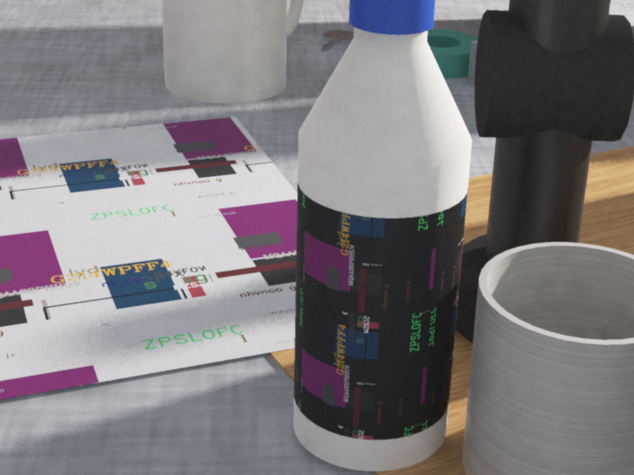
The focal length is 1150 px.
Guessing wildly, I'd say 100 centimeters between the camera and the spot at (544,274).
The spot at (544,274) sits 46 centimeters from the camera.
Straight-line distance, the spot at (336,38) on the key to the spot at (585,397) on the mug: 62 centimeters.
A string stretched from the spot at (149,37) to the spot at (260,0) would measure 19 centimeters.
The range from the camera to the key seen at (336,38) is 97 centimeters.
